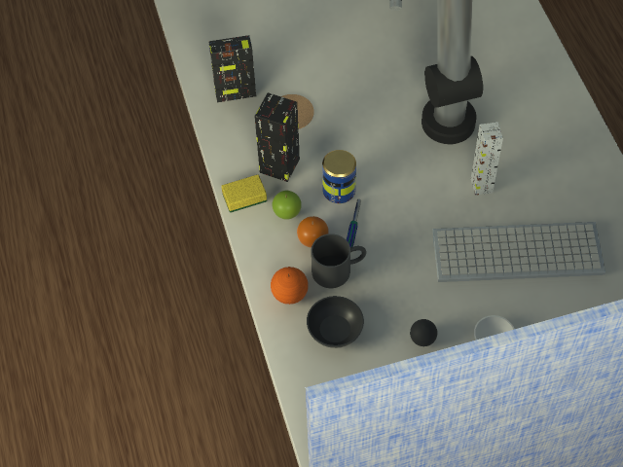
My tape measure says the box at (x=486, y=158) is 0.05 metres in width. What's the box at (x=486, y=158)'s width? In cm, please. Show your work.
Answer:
Actual span ≈ 5.0 cm (given)
There's nothing to calculate: the width is 5.0 cm.
